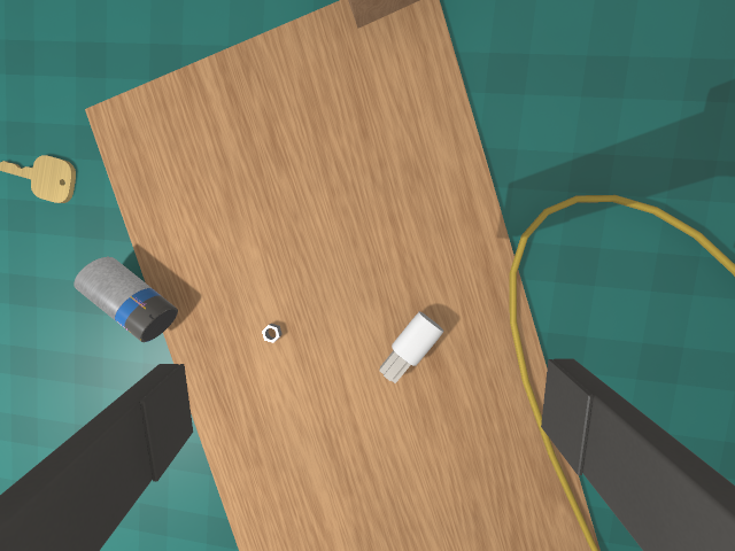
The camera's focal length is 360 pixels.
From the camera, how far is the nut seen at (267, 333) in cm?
21.7 centimeters.
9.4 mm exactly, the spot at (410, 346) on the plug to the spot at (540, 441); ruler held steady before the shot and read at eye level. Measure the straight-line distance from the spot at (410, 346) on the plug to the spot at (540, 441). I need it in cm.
9.4 mm can't be right. It looks like about 9.4 centimeters.
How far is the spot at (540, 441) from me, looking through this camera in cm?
20.6 centimeters.
